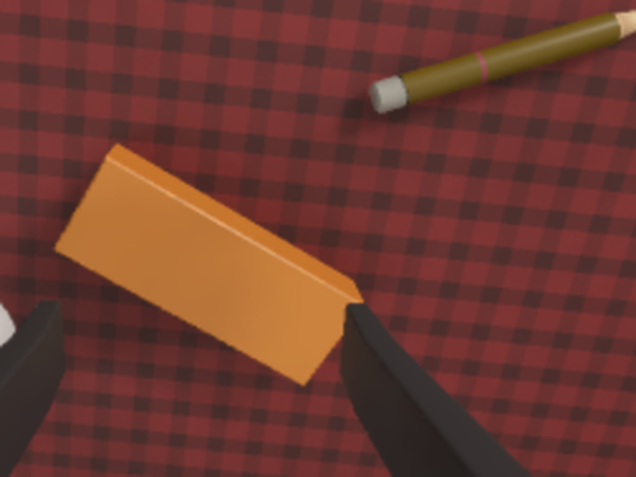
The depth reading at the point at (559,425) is 25.5 cm.
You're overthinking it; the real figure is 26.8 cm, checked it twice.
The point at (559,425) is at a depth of 26.8 cm.
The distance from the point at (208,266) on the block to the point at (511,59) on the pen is 11.8 cm.
